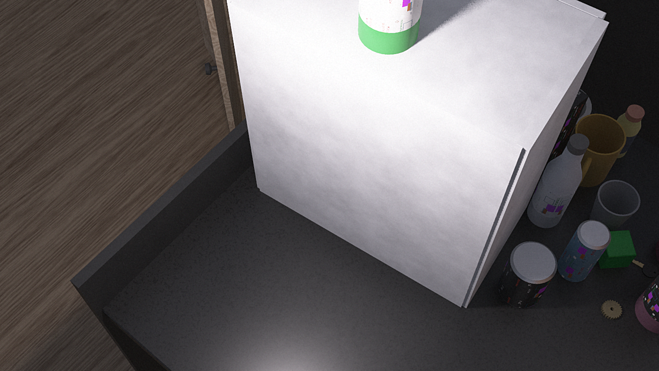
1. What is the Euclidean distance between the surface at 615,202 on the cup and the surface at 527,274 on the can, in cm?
About 27.1 cm, straight-line.
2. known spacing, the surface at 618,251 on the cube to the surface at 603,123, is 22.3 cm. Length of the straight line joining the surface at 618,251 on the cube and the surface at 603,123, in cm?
22.3 cm
